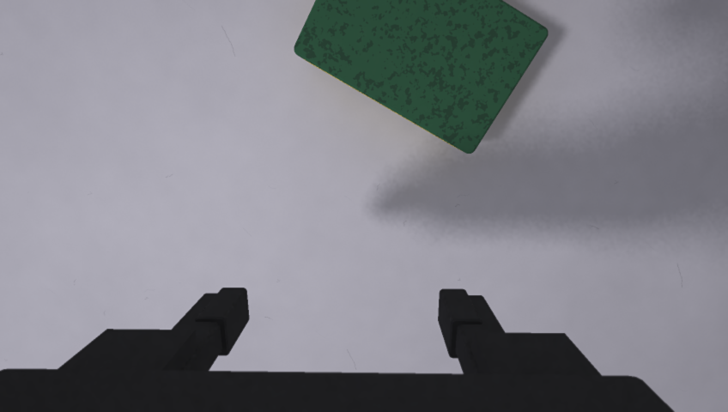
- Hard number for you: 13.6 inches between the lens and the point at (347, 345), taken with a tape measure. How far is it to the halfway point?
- 6.8 inches
